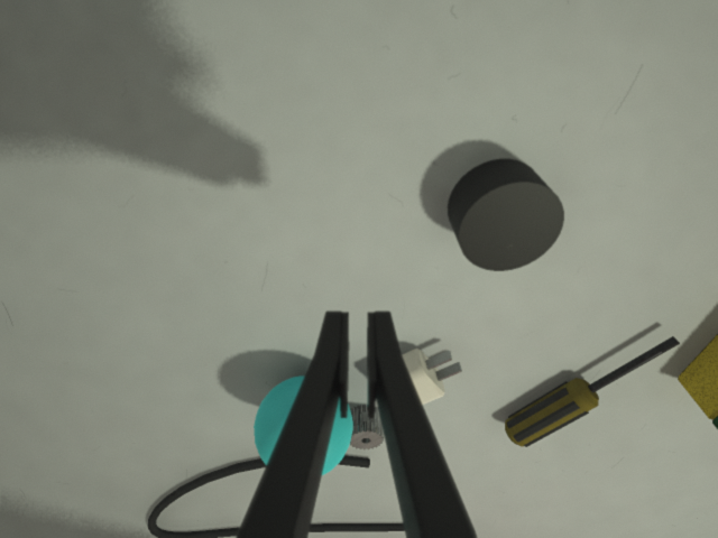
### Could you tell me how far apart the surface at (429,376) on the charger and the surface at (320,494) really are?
19.6 cm

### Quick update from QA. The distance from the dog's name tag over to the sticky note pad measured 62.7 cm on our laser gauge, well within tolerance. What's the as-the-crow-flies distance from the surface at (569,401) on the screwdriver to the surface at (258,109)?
24.2 cm

